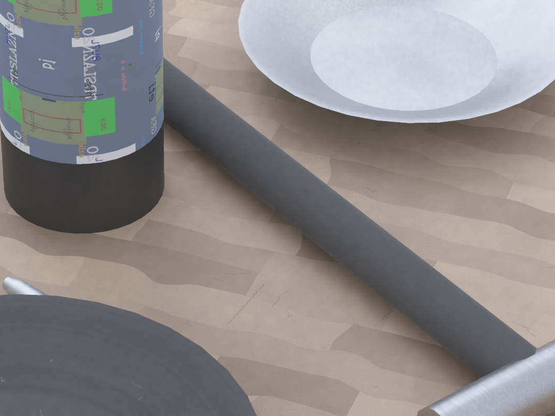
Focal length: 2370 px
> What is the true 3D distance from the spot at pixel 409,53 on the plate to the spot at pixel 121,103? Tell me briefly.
About 0.208 m apart.
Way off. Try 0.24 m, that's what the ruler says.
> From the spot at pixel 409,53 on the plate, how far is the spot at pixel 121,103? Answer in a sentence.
It comes to 0.24 m.
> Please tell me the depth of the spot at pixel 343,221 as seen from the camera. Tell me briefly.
1.227 m.
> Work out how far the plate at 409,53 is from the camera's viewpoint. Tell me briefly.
Depth: 1.395 m.
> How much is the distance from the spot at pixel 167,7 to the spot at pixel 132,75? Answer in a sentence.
I get 0.233 m.
